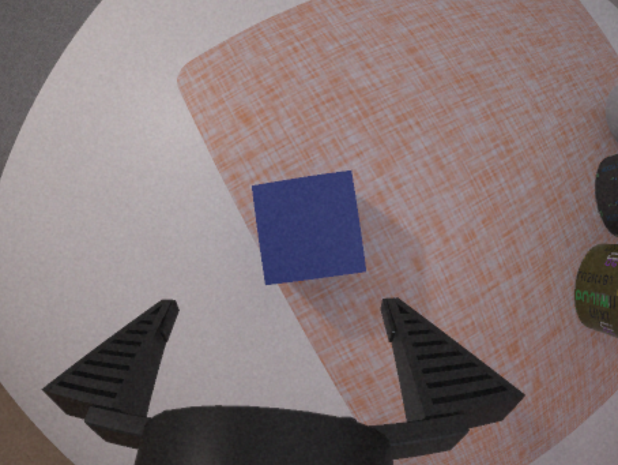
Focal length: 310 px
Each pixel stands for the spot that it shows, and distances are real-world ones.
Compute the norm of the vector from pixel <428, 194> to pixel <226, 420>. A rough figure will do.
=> 8 inches
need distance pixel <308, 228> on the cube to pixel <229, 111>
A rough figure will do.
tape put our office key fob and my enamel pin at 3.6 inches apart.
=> 5 inches
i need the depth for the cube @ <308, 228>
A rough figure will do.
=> 6 inches
